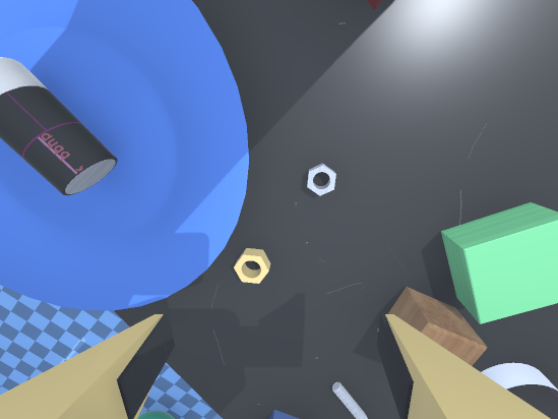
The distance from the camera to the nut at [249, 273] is 6 inches.
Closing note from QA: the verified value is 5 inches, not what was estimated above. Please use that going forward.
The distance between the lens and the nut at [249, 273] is 5 inches.
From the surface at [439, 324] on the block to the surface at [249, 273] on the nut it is 3 inches.
